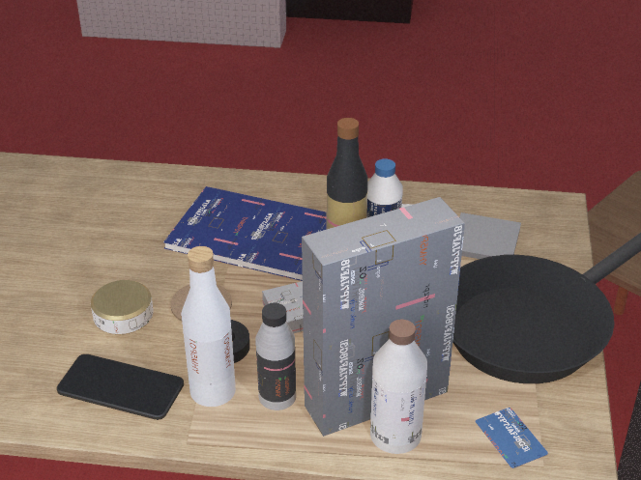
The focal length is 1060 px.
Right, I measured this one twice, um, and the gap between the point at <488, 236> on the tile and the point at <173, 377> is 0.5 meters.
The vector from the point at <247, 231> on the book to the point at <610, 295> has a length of 1.5 meters.
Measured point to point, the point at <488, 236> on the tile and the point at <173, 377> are 0.5 meters apart.
